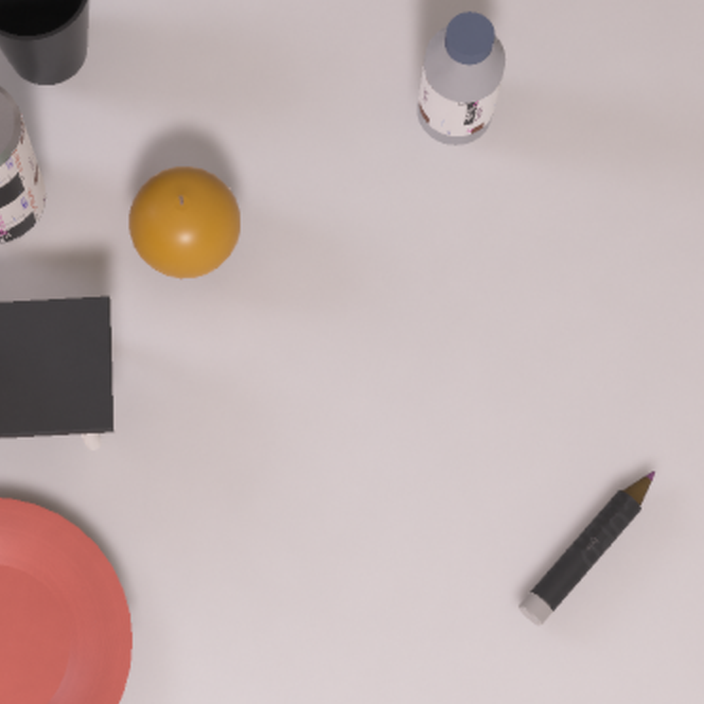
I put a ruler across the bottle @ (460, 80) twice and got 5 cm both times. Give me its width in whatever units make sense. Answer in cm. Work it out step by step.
True span: about 5.0 cm (from the question)
No estimate is needed, so the answer is 5.0 cm.
